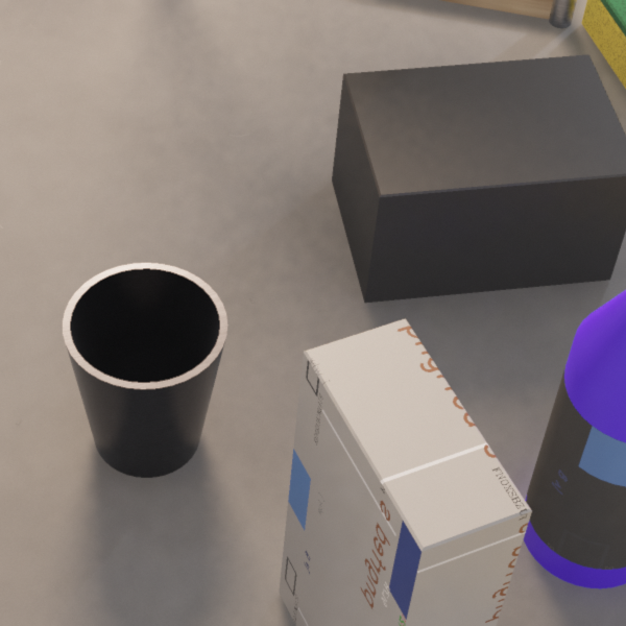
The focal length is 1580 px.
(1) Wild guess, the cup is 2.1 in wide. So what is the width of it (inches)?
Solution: About 2.5 in
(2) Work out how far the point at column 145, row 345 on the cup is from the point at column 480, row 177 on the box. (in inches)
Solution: About 6.6 in
